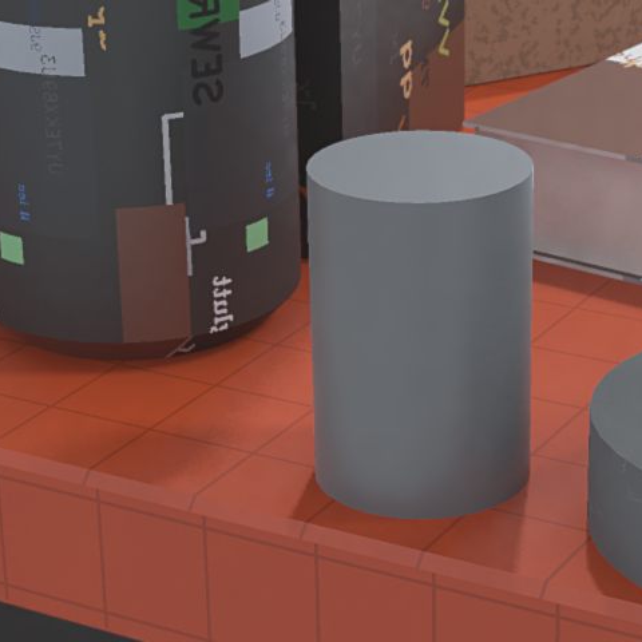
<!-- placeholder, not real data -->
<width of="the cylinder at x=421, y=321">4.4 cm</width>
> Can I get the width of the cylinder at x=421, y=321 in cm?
3.4 cm.
